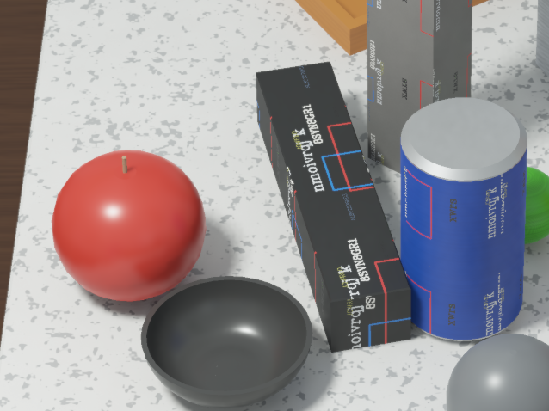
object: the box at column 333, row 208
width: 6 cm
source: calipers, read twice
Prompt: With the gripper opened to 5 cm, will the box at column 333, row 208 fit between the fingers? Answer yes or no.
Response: No

